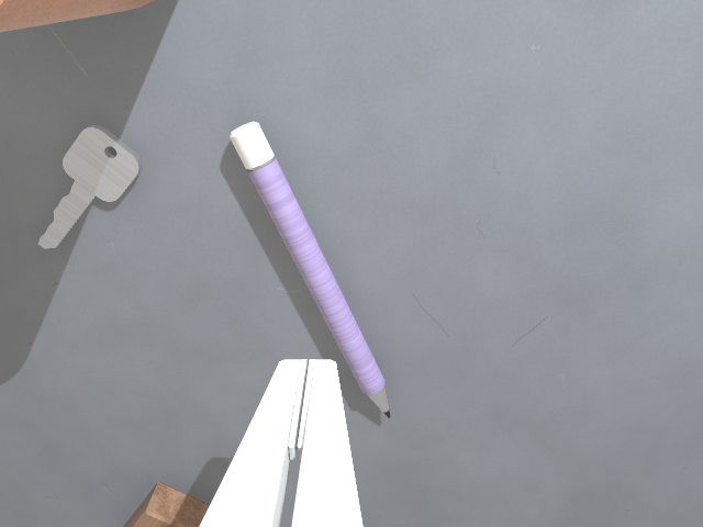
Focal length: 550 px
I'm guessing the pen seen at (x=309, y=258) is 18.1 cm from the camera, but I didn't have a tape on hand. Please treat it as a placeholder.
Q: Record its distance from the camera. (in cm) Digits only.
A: 18.8
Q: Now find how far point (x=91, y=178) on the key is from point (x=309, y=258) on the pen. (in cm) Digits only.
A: 7.8
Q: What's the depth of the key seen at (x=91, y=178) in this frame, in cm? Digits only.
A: 18.4
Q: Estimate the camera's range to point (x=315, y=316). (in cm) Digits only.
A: 21.1
